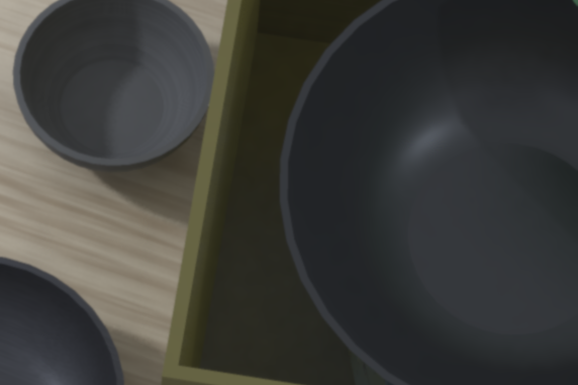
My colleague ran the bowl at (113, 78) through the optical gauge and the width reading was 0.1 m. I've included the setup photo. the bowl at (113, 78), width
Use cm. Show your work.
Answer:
Physical size ≈ 10.0 cm (given)
So the width is 10.0 cm.
